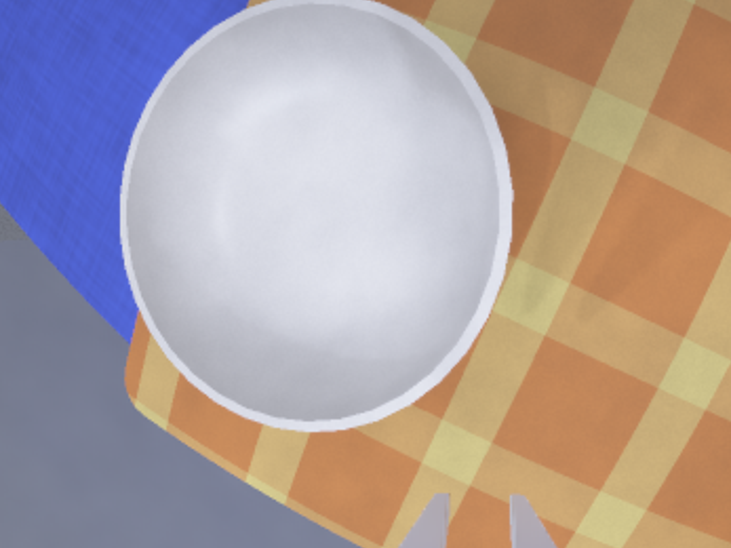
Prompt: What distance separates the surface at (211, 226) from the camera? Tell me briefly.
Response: Roughly 18 cm.

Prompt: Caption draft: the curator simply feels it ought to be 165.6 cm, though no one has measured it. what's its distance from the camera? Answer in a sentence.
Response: The depth is 18 cm.

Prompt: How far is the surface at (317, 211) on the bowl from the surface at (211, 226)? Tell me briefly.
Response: roughly 3.6 cm

